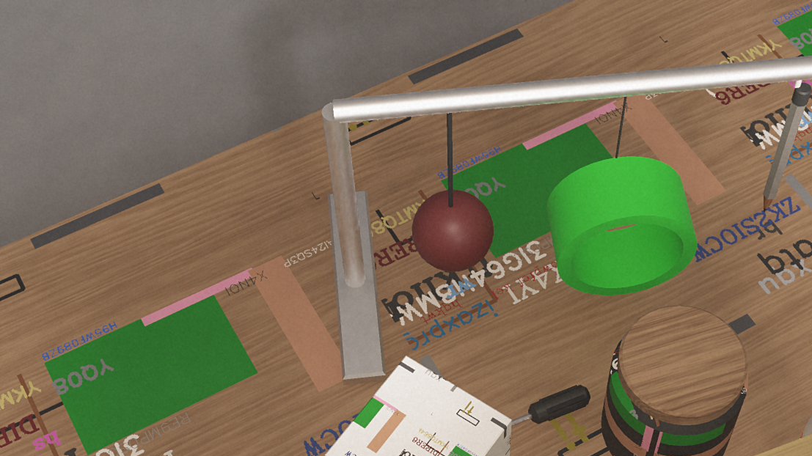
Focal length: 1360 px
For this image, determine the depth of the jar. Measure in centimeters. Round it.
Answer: I'd estimate 83 cm.
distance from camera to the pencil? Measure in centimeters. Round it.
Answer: It's roughly 89 cm from the lens.
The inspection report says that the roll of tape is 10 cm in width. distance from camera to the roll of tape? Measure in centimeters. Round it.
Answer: That's 95 cm.
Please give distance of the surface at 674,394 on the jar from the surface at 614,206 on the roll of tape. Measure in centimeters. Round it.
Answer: Straight line: 14 cm.
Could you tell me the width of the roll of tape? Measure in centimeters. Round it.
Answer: I'll go with the given 10 cm.
